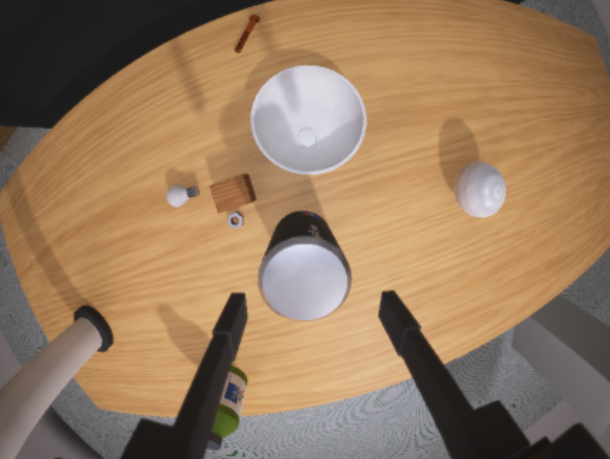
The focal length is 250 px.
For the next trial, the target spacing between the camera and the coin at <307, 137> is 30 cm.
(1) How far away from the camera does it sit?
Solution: 25 cm
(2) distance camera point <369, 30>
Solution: 23 cm
